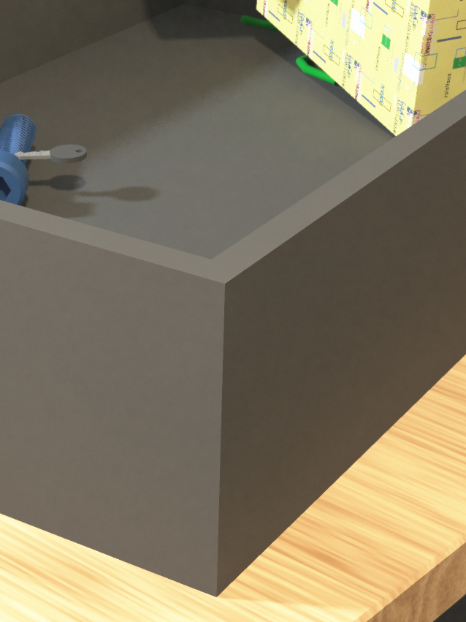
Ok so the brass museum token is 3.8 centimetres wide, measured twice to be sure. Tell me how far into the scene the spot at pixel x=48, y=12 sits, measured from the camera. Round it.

105 centimetres.

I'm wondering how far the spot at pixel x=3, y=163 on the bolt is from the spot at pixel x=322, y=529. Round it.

31 centimetres.

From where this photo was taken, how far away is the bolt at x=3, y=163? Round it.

83 centimetres.

